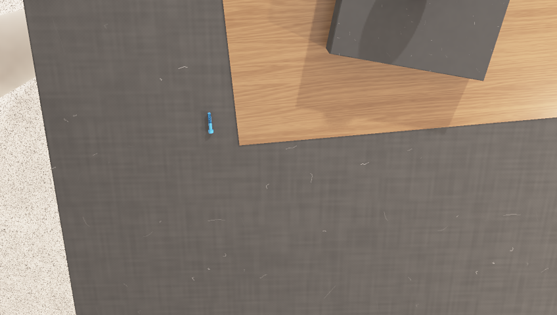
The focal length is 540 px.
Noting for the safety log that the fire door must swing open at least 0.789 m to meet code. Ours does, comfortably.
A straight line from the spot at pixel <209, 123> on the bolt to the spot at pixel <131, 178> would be 0.096 m long.
